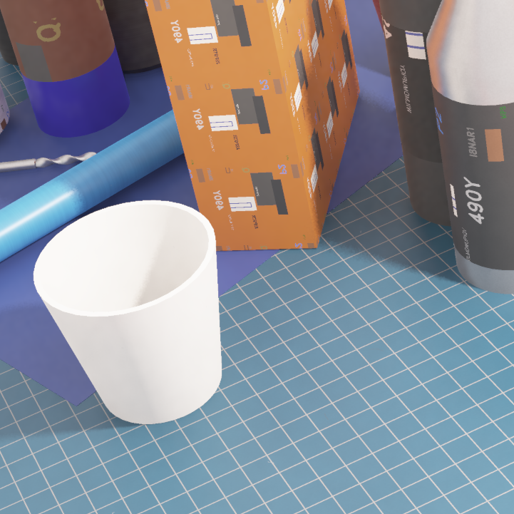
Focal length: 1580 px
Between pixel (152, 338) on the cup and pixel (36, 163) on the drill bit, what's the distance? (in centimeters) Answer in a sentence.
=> It's about 27.2 centimeters.
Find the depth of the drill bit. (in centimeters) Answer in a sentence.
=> I'd estimate 94.6 centimeters.
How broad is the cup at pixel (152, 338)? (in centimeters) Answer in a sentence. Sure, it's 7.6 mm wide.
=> About 7.6 centimeters, going by the photo. Is 7.6 mm a typo?
